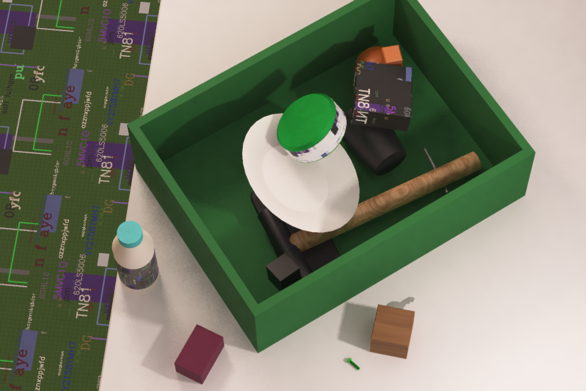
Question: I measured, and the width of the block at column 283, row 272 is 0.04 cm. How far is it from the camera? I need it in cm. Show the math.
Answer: 0.04 cm can't be right, so I'll go by the picture.
Physical span: about 3.8 cm
Edges: (270, 281), (295, 263)
Apparent span = sqrt((295 - 270)^2 + (281 - 263)^2) = 31 px
Focal length: about 1750 px
Depth = focal length * physical span / apparent span = 1750 * 3.8 / 31 = 214.5 cm
